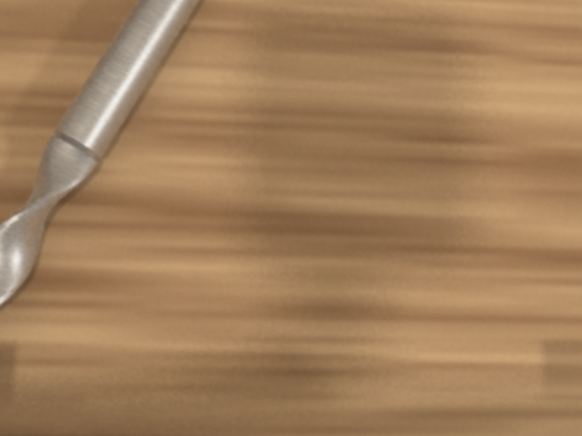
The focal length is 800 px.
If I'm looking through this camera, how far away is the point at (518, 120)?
13.4 cm.
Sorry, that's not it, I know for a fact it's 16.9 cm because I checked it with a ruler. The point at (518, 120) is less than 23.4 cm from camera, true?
Yes.
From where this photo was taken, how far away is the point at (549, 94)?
17 cm.
